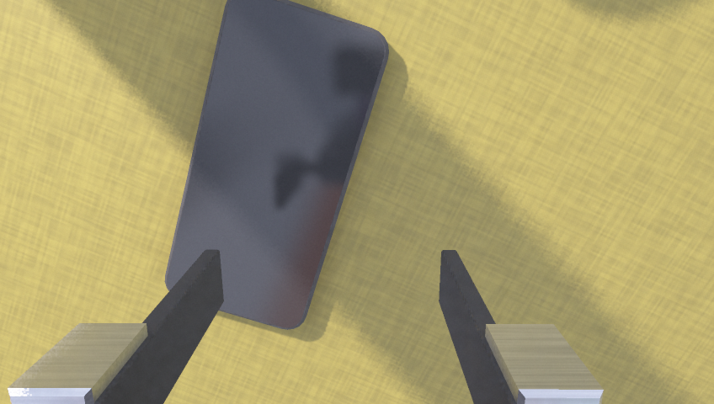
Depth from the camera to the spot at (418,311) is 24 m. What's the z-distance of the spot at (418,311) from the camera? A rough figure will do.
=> It looks closer to 24 centimetres, so I'd double-check that 24 m.
